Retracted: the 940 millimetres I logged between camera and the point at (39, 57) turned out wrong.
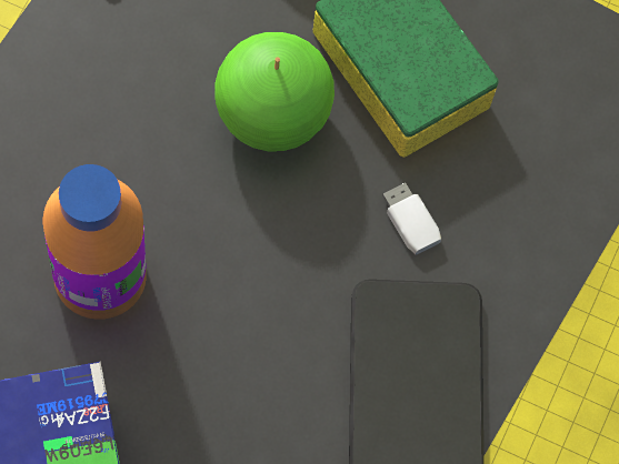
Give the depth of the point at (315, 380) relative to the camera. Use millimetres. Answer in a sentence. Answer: I'd estimate 1046 millimetres.
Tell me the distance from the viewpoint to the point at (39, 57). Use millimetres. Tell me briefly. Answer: 1105 millimetres.
